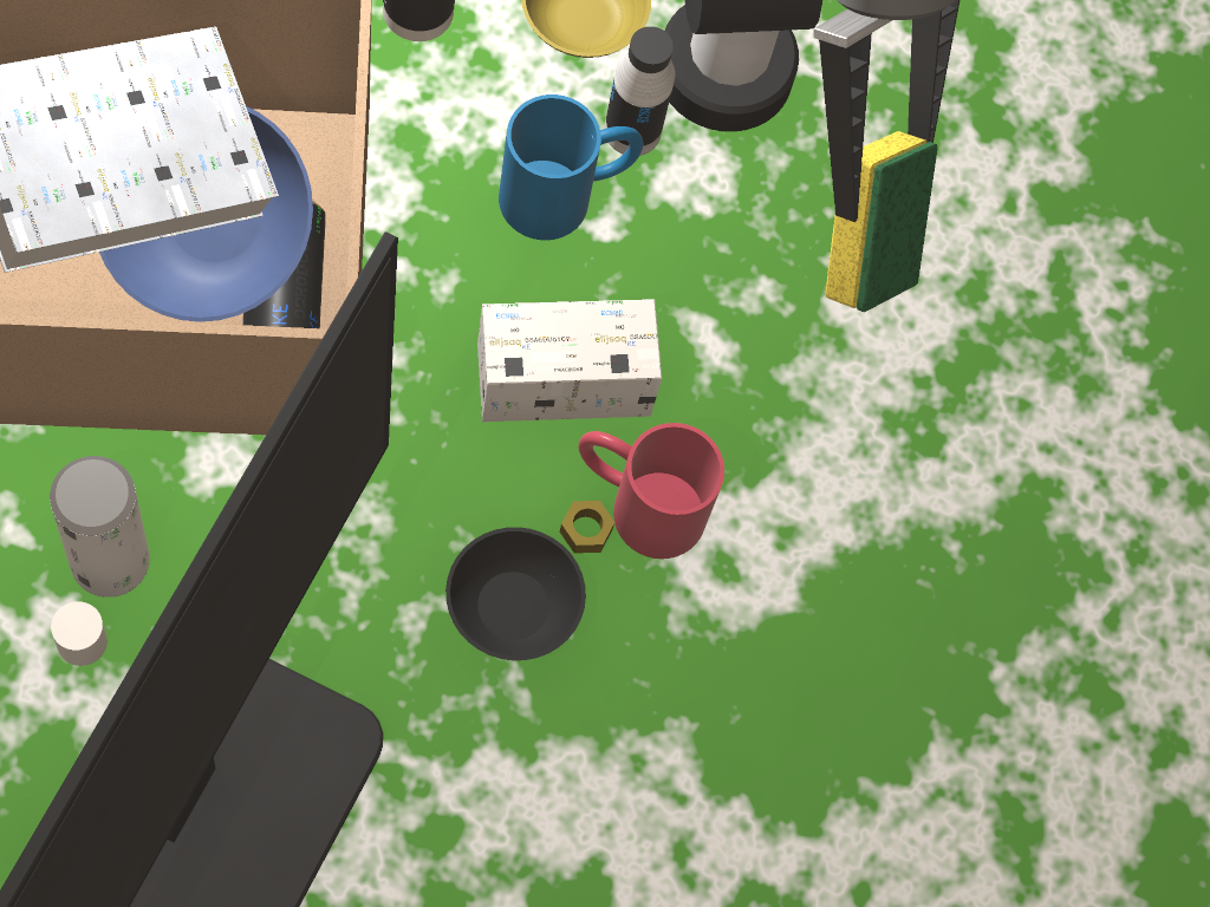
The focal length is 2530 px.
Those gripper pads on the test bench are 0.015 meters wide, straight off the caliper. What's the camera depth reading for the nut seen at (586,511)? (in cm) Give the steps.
Physical size ~ 3.6 cm
Opposite edges: (560, 526), (612, 526)
Size in pixels = 612 - 560 = 52 px
Depth = focal length * physical size / size in pixels = 2530 * 3.6 / 52 = 175.2 cm
